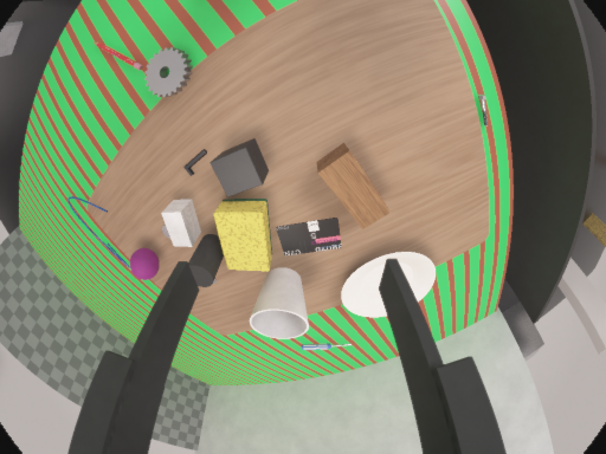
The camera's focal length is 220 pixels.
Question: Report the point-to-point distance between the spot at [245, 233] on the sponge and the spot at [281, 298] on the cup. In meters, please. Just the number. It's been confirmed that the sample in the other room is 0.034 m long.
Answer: 0.099

